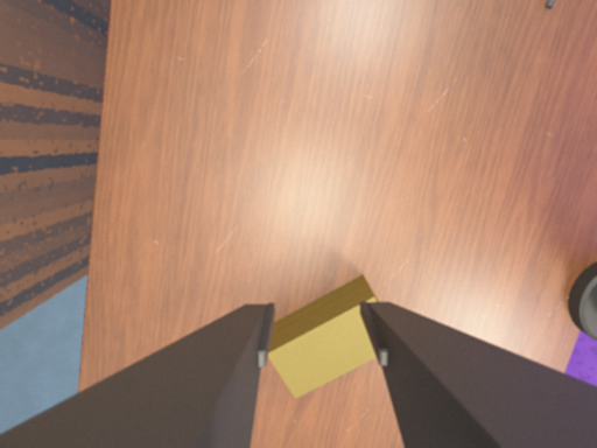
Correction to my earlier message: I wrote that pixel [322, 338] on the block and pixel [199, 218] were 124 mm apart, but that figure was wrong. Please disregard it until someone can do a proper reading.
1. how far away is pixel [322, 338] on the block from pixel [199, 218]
About 162 mm apart.
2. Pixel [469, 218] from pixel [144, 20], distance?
About 350 mm.
